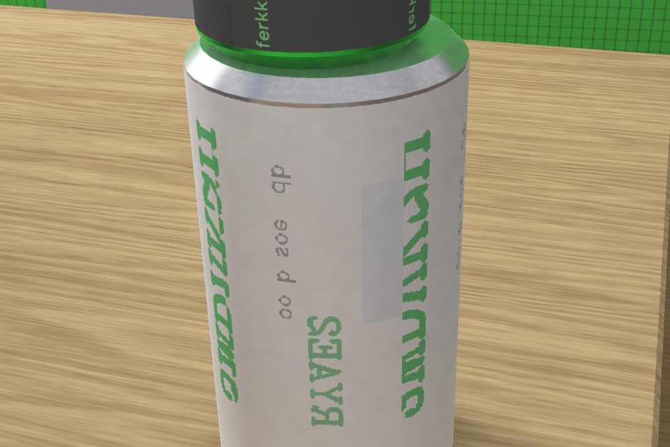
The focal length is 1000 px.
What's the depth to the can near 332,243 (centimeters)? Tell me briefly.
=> Approximately 21.8cm.
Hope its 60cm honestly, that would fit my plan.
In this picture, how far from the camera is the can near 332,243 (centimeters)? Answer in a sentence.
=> I'd estimate 21.8cm.
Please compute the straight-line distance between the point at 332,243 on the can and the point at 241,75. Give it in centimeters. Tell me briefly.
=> approx 4.1cm
